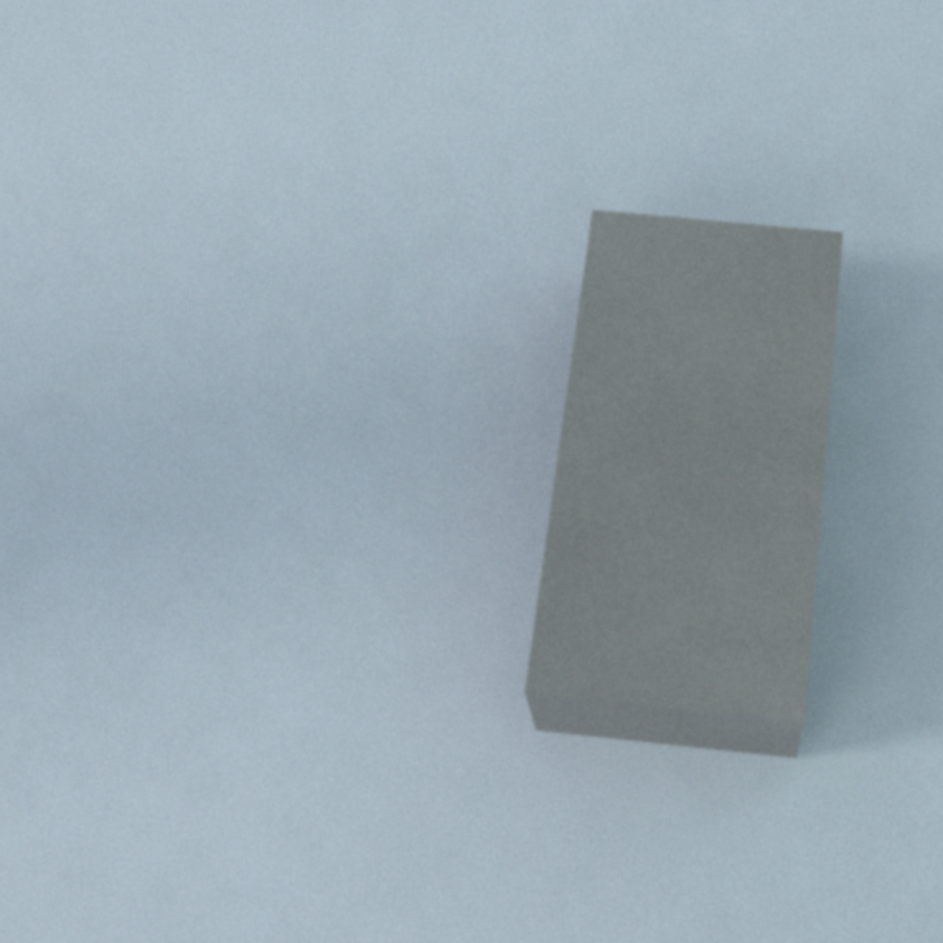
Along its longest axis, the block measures 0.069 m.
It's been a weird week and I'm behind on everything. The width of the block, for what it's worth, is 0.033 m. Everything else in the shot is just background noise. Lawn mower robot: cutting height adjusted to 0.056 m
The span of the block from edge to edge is 0.033 m.
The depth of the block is 0.243 m.
